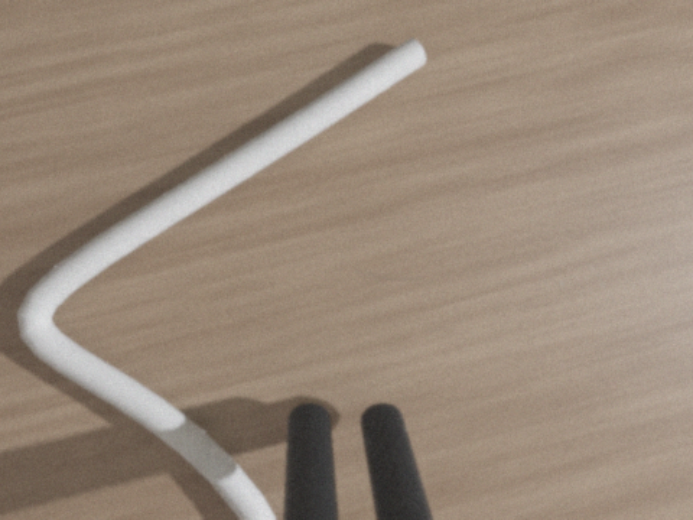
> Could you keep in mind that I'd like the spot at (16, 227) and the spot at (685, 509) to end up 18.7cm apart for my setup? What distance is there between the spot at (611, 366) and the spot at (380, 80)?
9.1cm.
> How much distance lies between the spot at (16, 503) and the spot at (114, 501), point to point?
2.2cm.
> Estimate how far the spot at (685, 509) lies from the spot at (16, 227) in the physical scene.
17.8cm.
